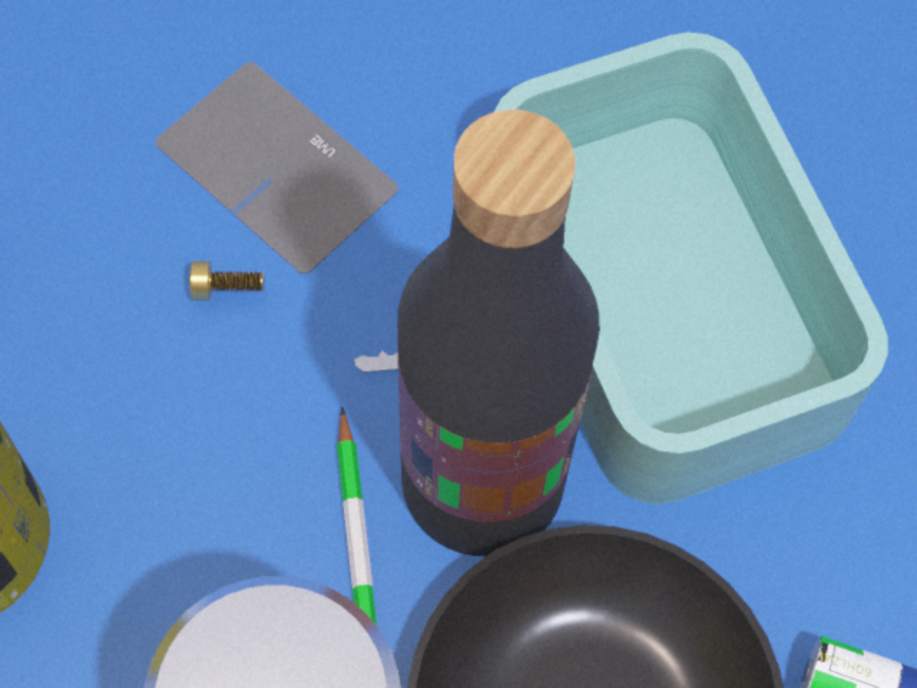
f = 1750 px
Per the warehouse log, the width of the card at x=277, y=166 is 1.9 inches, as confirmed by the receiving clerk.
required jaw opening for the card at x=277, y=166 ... 1.9 inches
